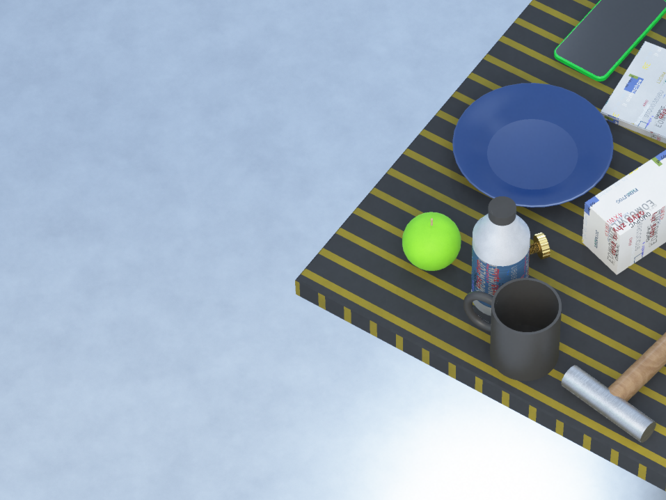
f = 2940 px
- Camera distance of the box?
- 3.23 metres.
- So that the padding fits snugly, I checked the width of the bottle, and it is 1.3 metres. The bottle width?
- About 0.06 metres, going by the photo. Is 1.3 metres a typo?
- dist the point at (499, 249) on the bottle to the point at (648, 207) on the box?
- 0.2 metres.
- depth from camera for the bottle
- 3.14 metres.
